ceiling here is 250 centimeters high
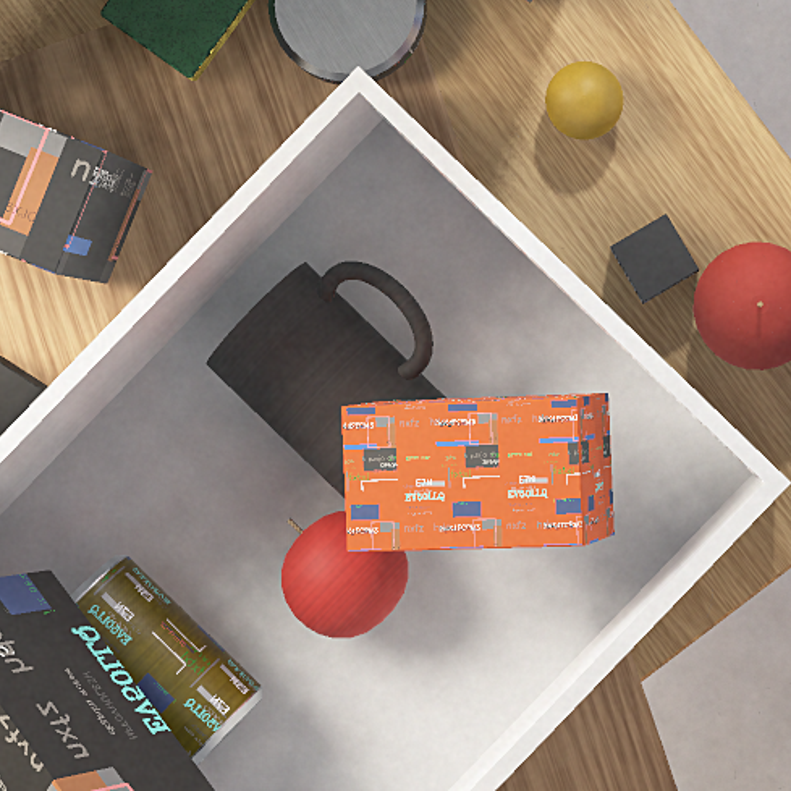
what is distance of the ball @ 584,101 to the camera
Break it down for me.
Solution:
Physical size: about 4.2 cm
Edge pixels: (556, 128), (611, 73)
Size in the image = sqrt((611 - 556)^2 + (128 - 73)^2) = 78 px
Focal length: about 3310 px
Distance from the camera = focal length * physical size / size in the image = 3310 * 4.2 / 78 = 178.2 cm
